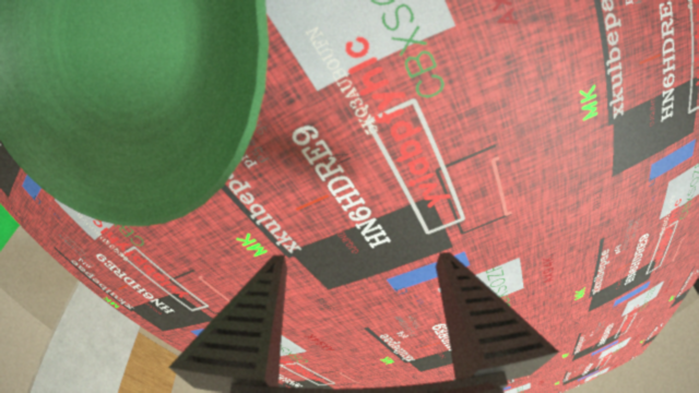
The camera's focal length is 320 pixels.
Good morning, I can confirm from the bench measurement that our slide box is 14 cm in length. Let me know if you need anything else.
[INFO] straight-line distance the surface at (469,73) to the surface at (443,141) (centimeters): 4
